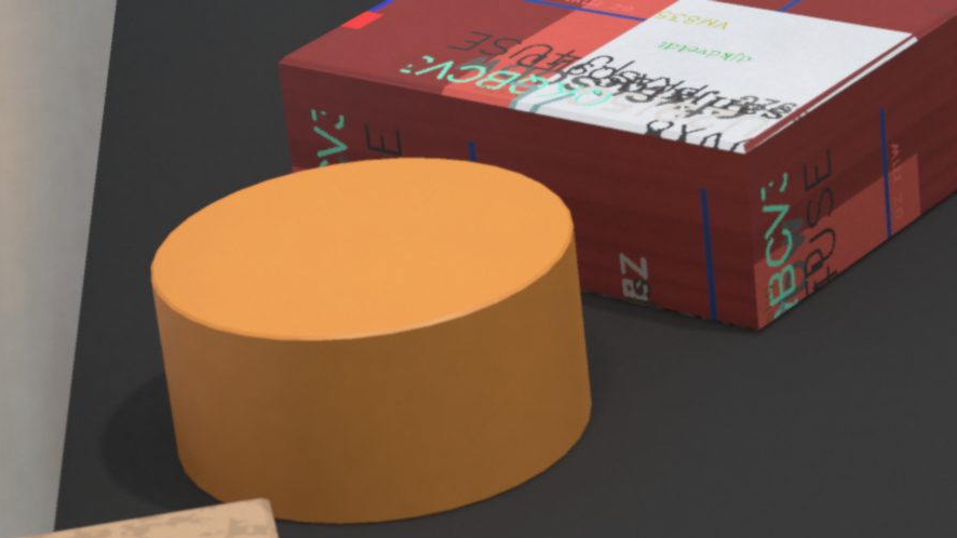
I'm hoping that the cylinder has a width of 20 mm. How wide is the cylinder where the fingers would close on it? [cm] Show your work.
Depth ~ 47.9 cm
Endpoints: (165, 368), (581, 314)
Apparent size = sqrt((581 - 165)**2 + (368 - 314)**2) = 419 px
Focal length ~ 3840 px
Real size = depth * apparent size / focal length = 47.9 * 419 / 3840 = 5.2 cm
